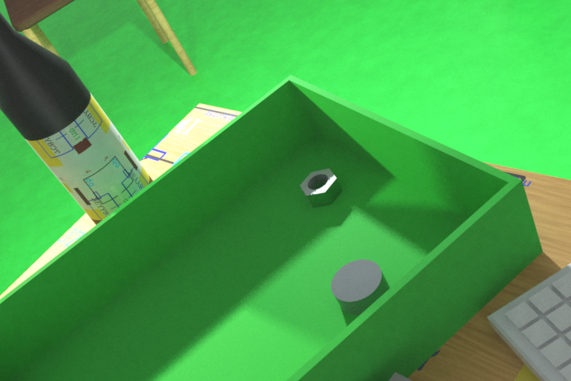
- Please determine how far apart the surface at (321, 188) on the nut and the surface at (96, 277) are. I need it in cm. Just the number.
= 22.9
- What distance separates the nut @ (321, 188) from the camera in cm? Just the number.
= 66.9
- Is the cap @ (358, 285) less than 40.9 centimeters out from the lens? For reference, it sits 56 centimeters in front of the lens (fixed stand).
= No.
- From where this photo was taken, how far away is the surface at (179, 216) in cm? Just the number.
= 70.9
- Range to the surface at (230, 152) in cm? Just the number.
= 71.3
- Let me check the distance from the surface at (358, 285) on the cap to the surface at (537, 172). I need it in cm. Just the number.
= 109.6
